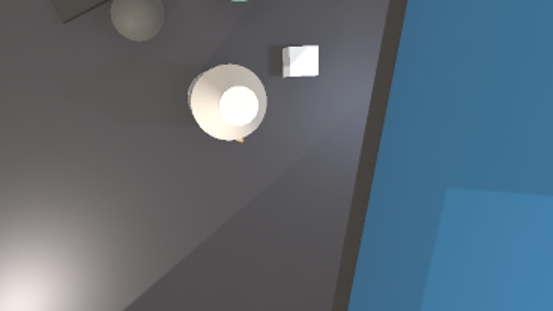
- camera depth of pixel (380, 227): 1.19 metres.
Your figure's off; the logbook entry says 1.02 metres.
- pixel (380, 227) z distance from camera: 1.02 metres.
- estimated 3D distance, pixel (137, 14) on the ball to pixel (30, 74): 0.13 metres.
